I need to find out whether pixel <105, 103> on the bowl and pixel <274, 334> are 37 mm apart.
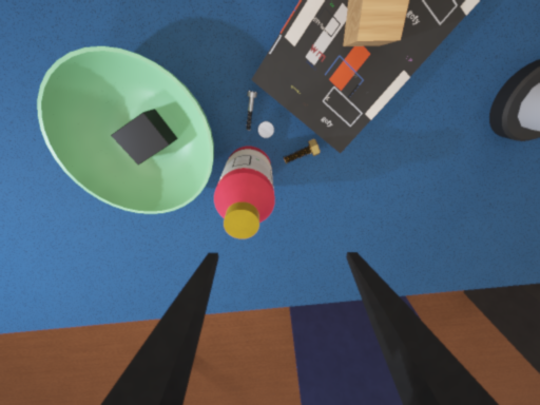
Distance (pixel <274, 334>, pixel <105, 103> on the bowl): 2054 mm
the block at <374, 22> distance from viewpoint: 177 mm
